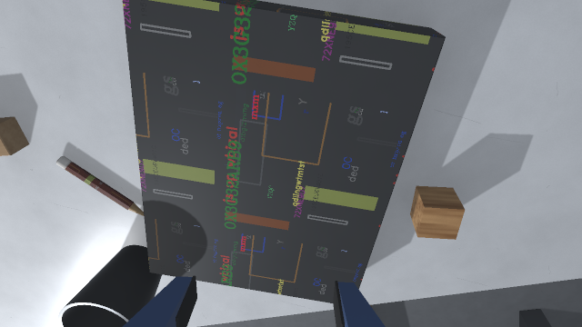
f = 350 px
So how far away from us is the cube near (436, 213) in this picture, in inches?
About 10.4 inches from the camera.

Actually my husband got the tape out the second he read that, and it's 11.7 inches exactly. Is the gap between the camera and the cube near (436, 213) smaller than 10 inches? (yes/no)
No

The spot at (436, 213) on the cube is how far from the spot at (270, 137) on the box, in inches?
Straight line: 6.1 inches.

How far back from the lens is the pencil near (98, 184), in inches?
The camera is 13.7 inches from the pencil near (98, 184).

